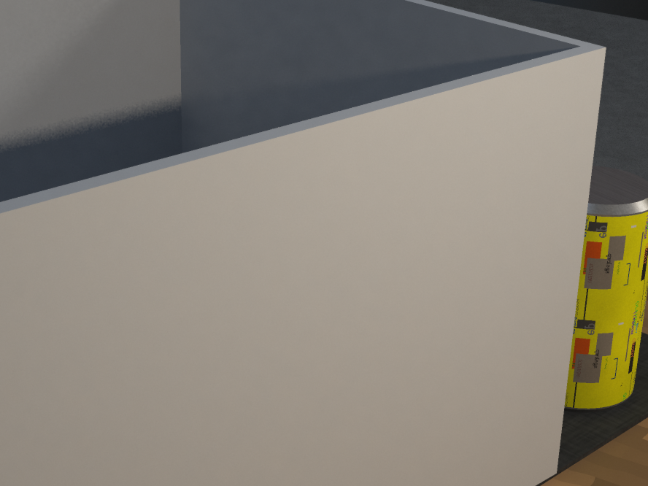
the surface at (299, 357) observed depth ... 52.1 cm.
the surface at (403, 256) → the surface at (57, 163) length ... 29.8 cm.
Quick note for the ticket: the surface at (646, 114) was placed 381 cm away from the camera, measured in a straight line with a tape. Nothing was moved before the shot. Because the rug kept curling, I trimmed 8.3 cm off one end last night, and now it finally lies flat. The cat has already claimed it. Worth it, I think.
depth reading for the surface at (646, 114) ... 381 cm.
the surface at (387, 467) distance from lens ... 53.3 cm.
